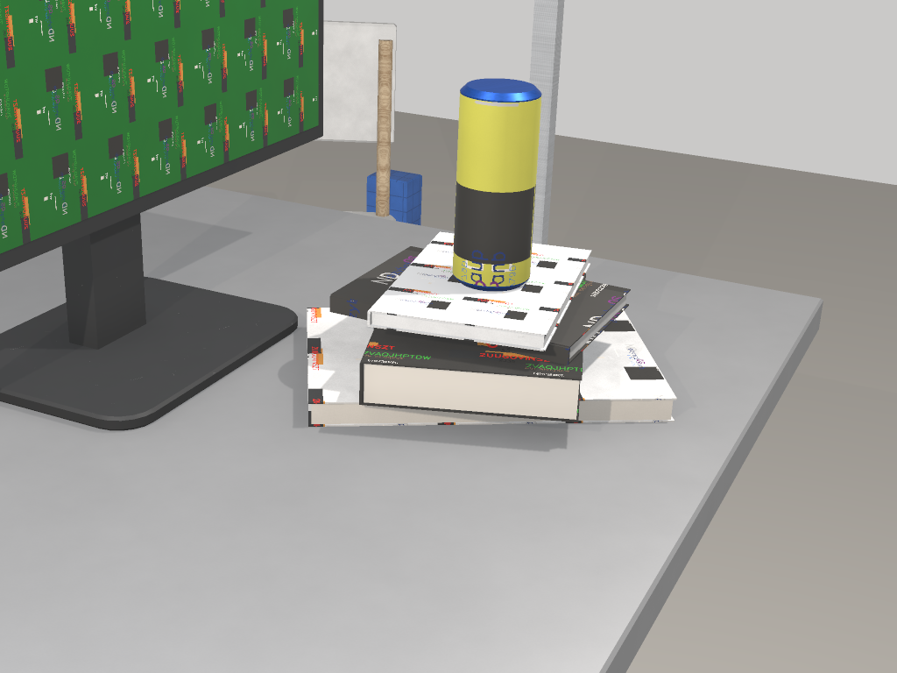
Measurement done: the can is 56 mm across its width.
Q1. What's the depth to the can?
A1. 933 mm

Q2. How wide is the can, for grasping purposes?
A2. 56 mm

